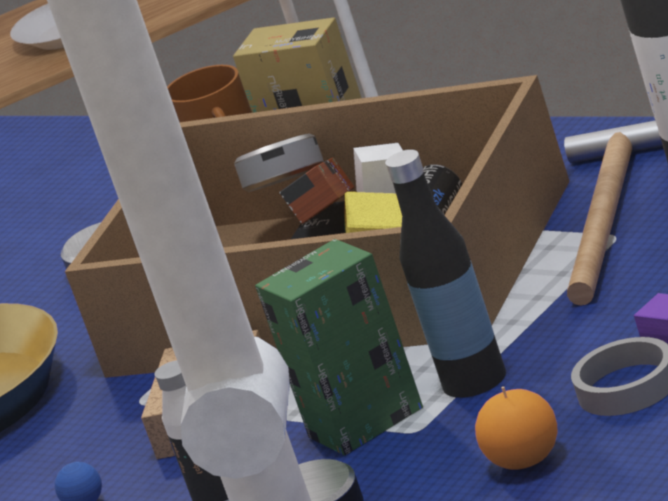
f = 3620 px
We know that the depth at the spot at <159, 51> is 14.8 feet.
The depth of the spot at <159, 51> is 14.8 feet.
